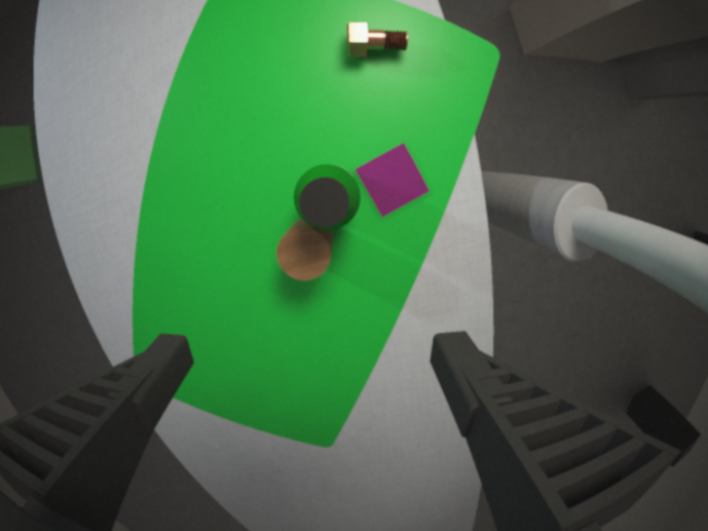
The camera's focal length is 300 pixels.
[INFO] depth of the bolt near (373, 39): 20 centimeters
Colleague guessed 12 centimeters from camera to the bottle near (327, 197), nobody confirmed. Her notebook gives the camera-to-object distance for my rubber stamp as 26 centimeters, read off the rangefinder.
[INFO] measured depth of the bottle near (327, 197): 18 centimeters
